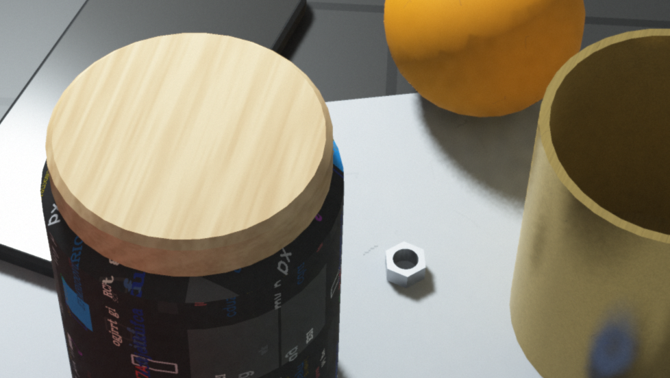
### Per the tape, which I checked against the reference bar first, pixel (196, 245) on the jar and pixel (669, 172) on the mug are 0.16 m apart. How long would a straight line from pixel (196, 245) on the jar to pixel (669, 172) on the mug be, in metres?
0.16 m

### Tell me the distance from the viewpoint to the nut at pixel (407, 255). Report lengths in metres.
0.459 m

